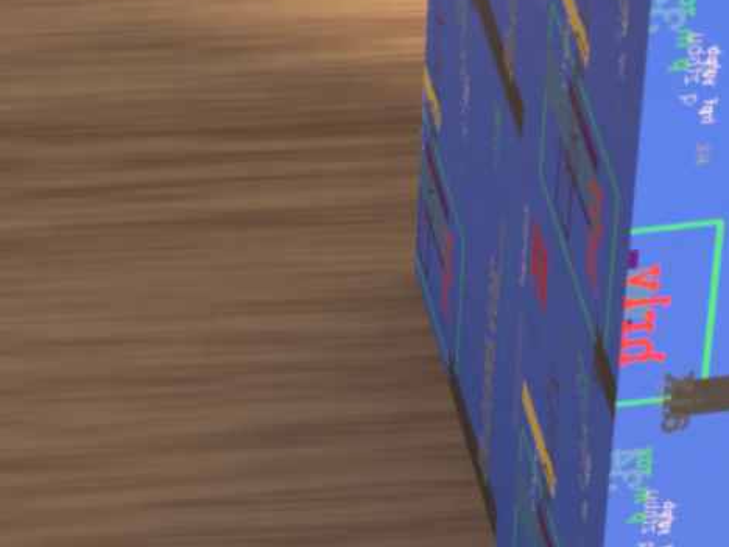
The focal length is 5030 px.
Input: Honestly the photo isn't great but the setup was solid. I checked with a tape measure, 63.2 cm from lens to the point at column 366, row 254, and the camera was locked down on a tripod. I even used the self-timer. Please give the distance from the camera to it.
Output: 63.2 cm
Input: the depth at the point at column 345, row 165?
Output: 64.4 cm
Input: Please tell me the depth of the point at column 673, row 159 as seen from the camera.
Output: 49.7 cm
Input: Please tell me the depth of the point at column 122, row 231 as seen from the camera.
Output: 63.4 cm
